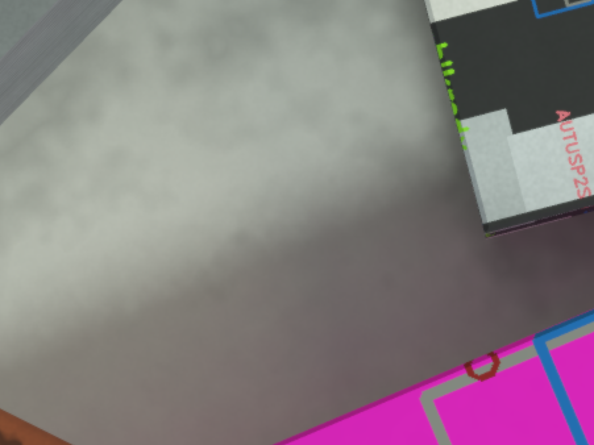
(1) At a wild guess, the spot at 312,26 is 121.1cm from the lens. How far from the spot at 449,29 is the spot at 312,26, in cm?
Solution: 3.7
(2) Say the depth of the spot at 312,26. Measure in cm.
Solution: 104.1
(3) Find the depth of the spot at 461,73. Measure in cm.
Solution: 101.2
